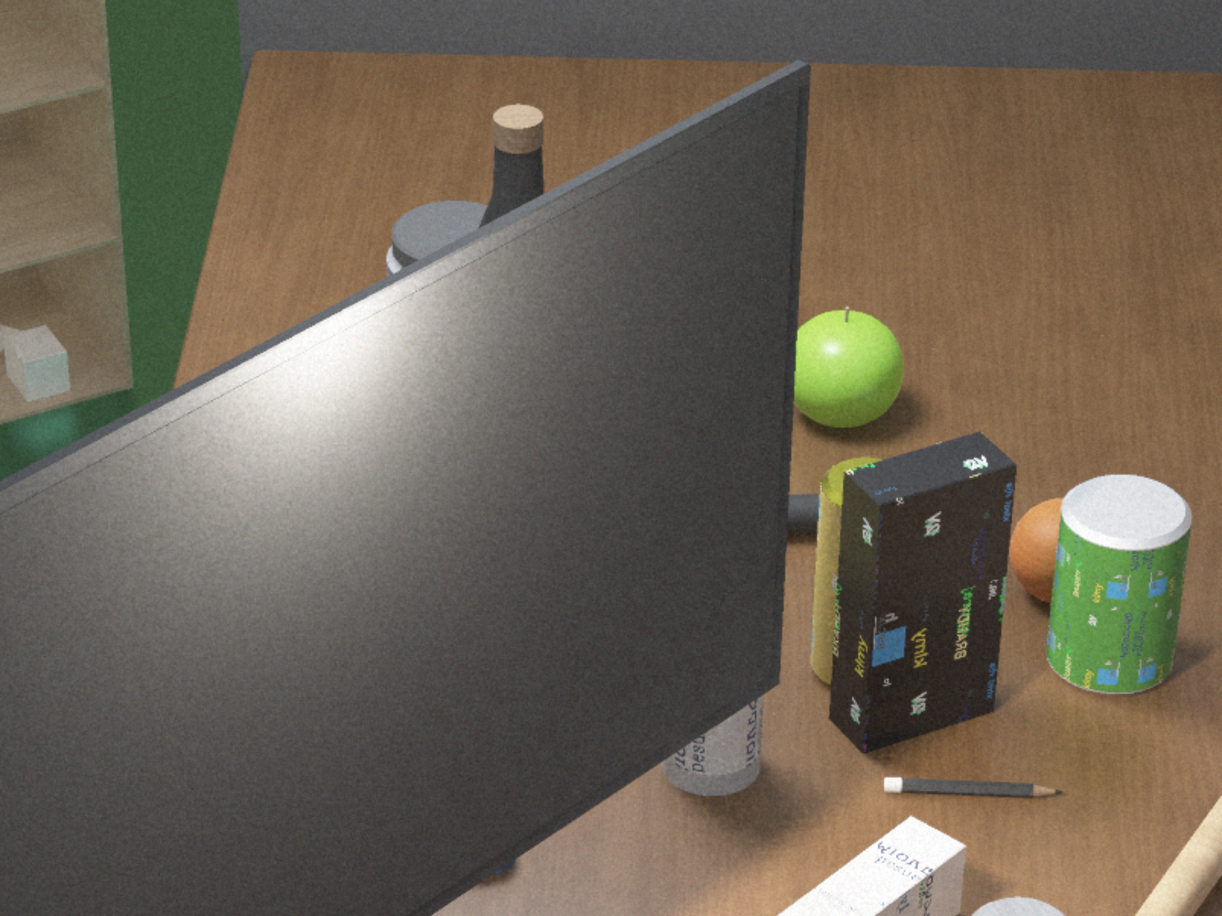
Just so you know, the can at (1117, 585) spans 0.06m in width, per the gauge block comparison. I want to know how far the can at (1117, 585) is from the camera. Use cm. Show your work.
Real size = 6.0 cm (given)
Opposite edges: (1055, 577), (1181, 592)
Apparent size = √((1181 - 1055)² + (592 - 577)²) = 127 px
Focal length ≈ 3840 px
Depth = focal length · real size / apparent size = 3840 · 6.0 / 127 = 181.4 cm
